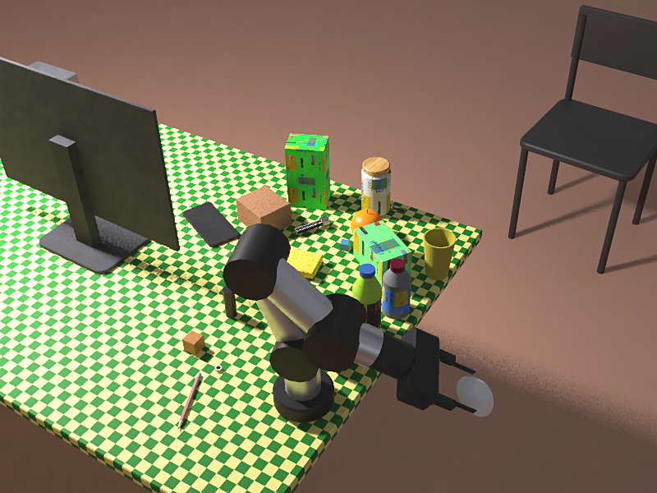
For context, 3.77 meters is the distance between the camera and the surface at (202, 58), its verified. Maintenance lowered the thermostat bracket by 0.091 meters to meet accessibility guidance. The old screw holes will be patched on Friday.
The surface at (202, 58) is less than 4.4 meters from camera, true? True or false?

True.

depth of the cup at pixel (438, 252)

1.36 meters.

